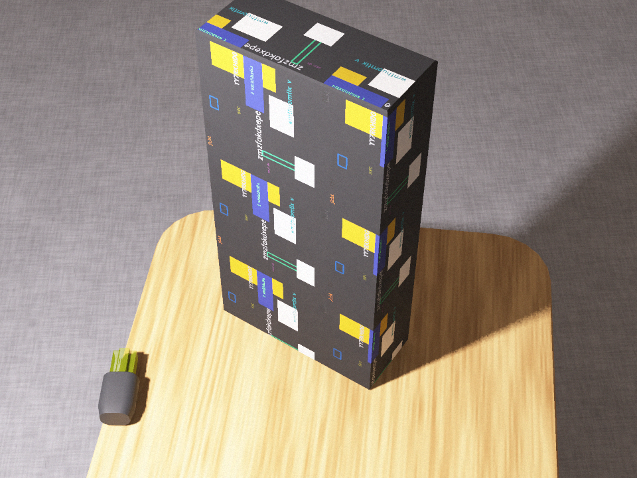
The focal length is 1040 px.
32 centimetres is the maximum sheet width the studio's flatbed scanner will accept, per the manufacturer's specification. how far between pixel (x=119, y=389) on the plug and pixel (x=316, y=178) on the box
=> 15.2 centimetres
